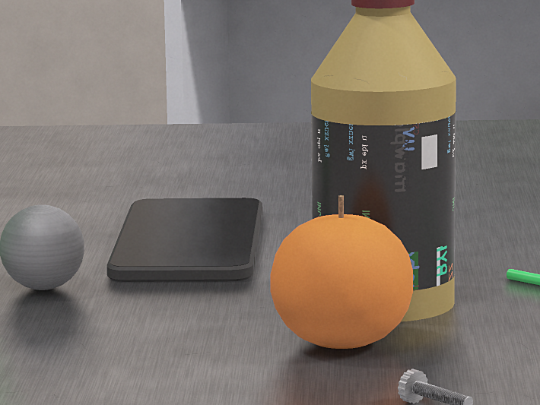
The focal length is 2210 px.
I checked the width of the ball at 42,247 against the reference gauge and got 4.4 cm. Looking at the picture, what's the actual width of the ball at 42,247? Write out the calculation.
Physical size: about 4.4 cm (from the question)
So the width is 4.4 cm.
